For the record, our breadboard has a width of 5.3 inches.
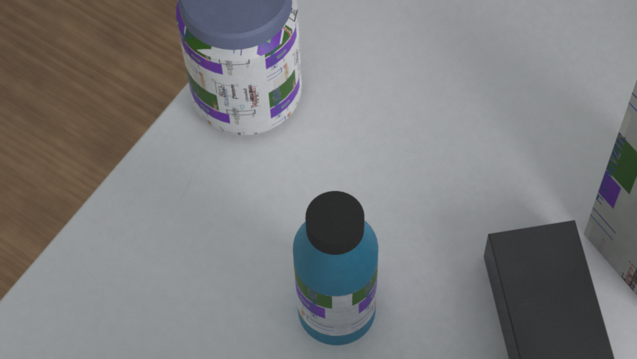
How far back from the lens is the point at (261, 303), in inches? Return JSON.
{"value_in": 31.5}
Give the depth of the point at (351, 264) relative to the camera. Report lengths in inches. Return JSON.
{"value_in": 27.8}
